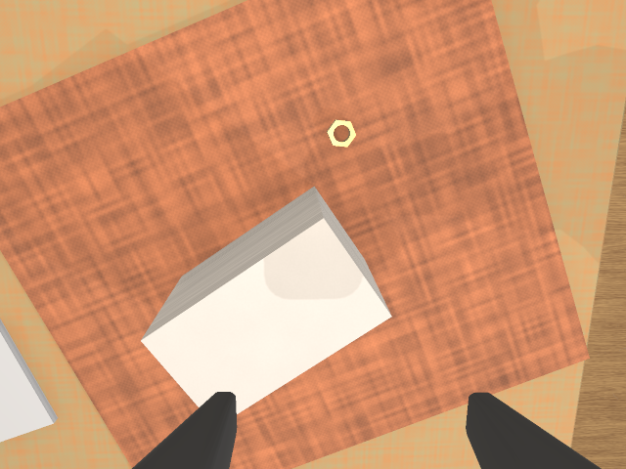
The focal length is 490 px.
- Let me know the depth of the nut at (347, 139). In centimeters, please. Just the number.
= 24.9
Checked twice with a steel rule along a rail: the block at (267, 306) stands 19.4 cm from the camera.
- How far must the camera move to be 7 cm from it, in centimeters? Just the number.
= 12.4
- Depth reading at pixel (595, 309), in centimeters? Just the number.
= 104.8
